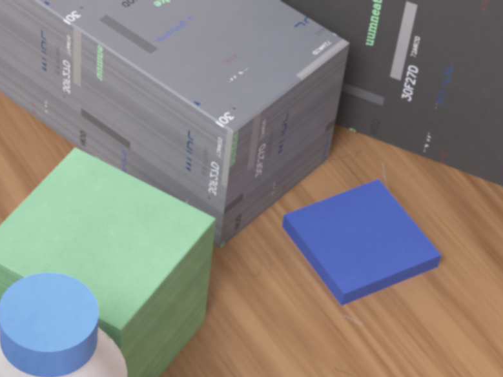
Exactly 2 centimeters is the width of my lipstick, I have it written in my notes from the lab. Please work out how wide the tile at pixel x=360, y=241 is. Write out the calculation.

Depth: about 62.9 cm
Edges: (308, 262), (412, 220)
Size in pixels = sqrt((412 - 308)^2 + (262 - 220)^2) = 112 px
Focal length: about 1580 px
Physical size = depth * size in pixels / focal length = 62.9 * 112 / 1580 = 4.5 cm
